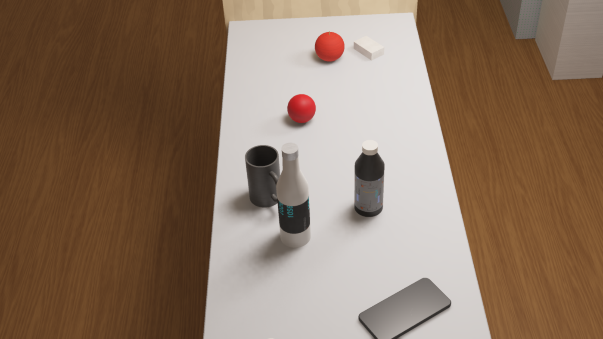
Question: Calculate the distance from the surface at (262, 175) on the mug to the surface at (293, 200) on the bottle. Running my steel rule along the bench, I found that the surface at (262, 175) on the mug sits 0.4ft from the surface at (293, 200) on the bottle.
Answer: 0.4ft

